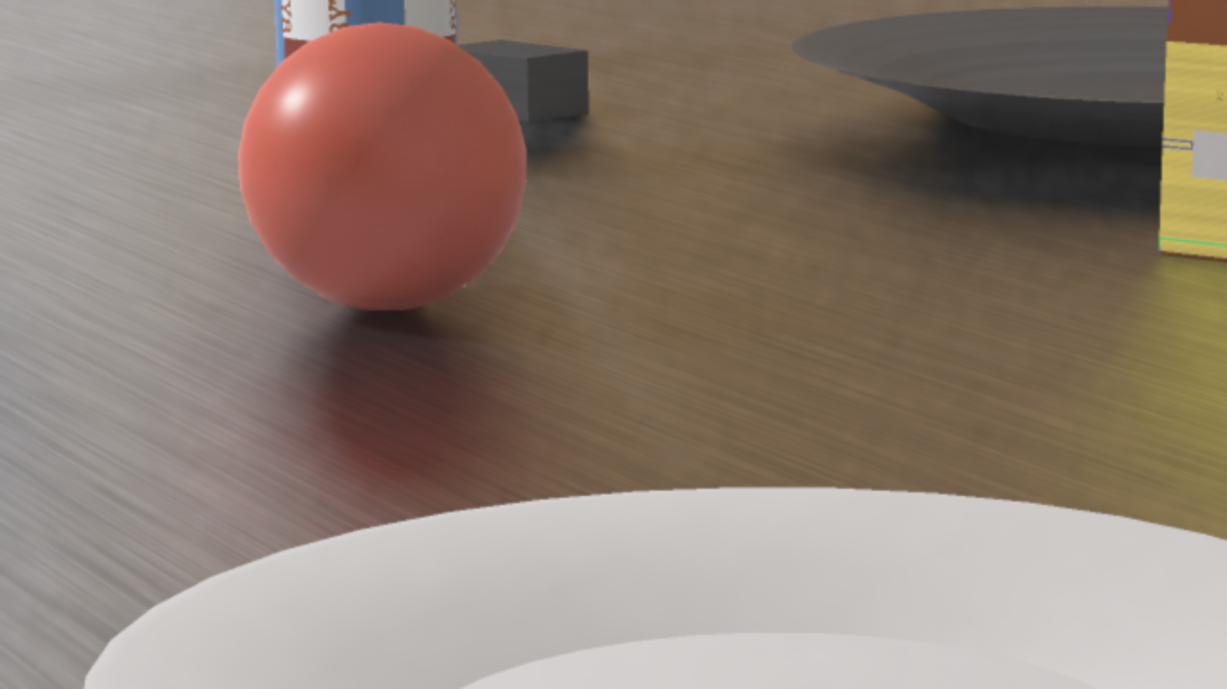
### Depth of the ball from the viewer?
Approximately 0.724 m.

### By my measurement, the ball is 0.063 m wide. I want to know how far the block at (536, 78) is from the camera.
Approximately 1.015 m.

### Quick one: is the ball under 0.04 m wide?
No.

